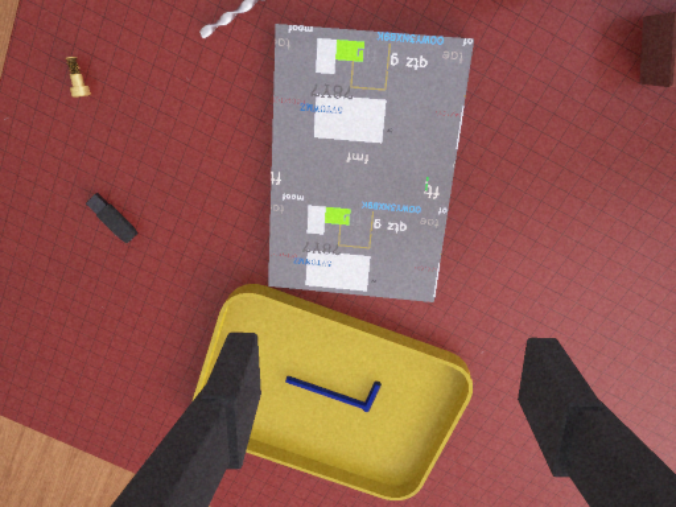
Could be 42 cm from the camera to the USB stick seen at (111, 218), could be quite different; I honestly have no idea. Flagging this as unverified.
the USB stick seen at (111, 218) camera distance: 40.9 cm
